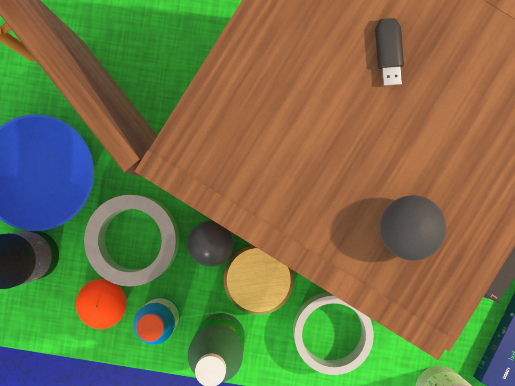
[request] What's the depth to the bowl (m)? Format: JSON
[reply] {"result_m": 1.096}
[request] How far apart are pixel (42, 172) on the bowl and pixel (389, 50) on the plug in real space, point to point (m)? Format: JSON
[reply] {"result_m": 0.623}
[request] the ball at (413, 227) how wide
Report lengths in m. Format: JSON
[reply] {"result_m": 0.042}
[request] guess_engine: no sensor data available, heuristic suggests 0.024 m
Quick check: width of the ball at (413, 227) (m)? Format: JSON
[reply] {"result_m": 0.042}
